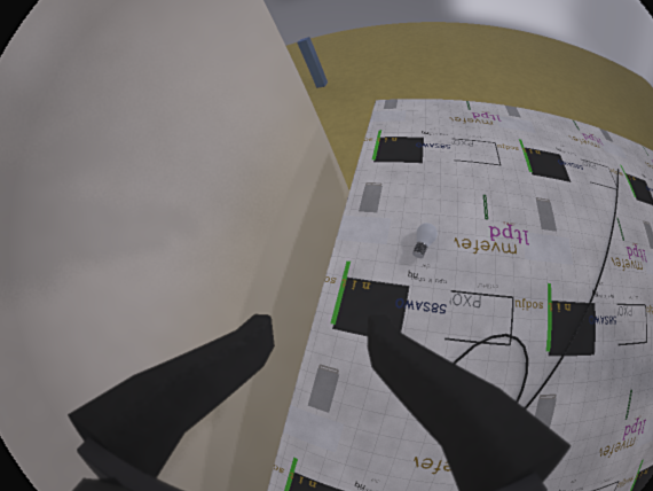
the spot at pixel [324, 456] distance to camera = 193 mm
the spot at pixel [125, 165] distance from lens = 179 mm
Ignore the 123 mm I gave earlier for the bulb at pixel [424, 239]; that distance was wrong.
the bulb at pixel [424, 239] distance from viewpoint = 249 mm
